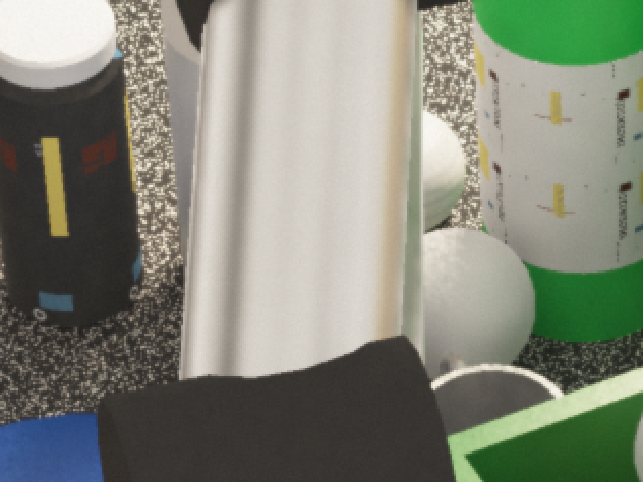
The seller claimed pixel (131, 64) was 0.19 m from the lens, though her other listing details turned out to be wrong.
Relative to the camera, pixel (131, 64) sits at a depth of 2.8 m.
